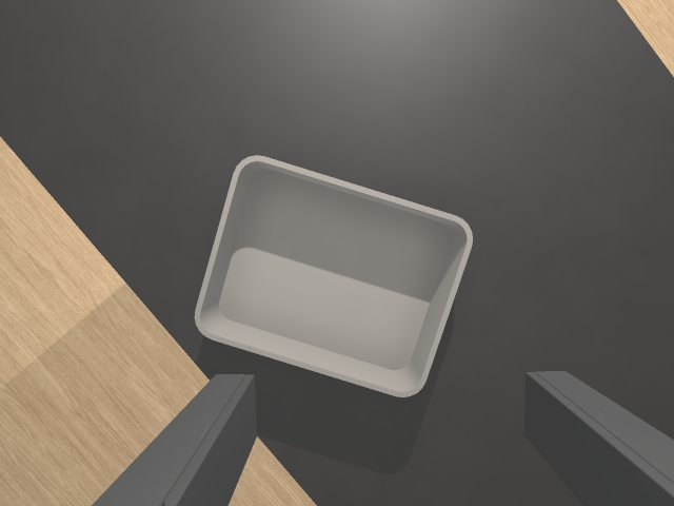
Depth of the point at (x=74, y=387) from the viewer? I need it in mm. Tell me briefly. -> That's 1356 millimeters.
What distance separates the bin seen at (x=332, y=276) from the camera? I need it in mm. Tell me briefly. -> Depth: 396 millimeters.
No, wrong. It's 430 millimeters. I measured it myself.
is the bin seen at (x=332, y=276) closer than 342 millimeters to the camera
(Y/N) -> N
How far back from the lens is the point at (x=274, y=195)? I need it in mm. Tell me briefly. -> 424 millimeters.
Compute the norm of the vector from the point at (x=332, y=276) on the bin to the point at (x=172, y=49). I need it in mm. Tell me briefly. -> Straight line: 323 millimeters.
